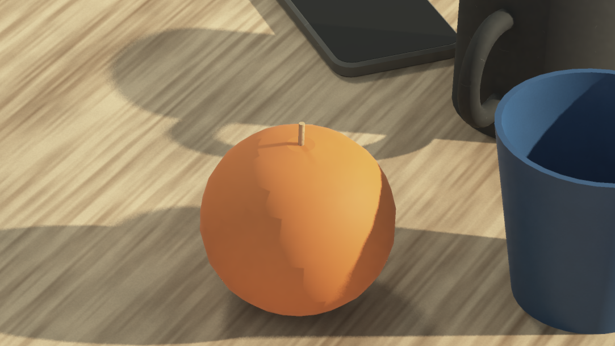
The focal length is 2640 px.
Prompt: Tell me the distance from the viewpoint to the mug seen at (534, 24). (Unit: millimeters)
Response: 1188 mm

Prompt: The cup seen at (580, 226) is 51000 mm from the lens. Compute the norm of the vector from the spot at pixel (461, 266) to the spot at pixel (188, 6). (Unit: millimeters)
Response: 248 mm

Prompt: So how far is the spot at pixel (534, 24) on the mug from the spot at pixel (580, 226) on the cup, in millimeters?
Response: 151 mm

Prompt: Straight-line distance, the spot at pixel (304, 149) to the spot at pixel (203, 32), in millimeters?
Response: 232 mm

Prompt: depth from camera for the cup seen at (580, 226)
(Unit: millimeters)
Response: About 1066 mm, going by the photo. Is 51000 mm a typo?

